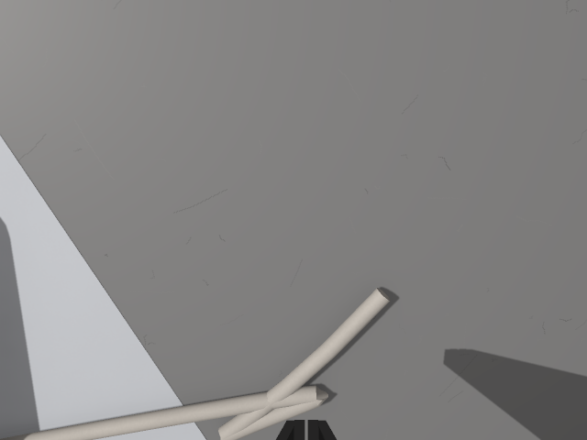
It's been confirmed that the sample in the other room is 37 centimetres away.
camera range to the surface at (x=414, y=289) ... 18.7 centimetres.
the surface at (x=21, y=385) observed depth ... 19.5 centimetres.
